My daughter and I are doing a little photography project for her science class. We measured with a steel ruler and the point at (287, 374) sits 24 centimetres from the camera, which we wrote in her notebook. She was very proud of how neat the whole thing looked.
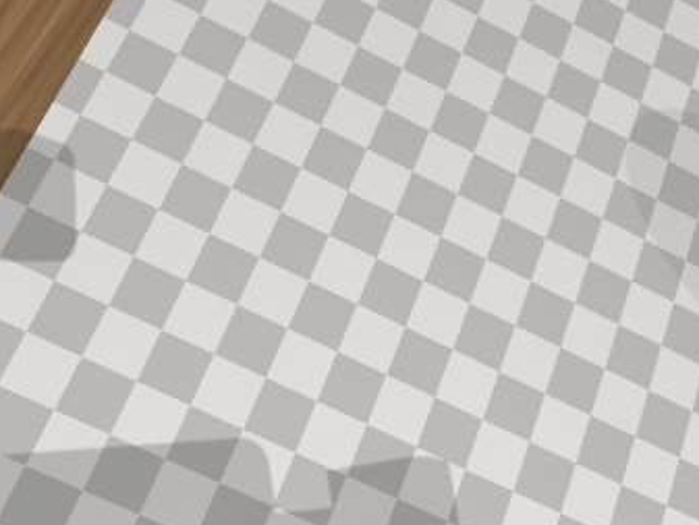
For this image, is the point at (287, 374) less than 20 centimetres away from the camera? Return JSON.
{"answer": false}
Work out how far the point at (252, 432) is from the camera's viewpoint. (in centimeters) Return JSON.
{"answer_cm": 23}
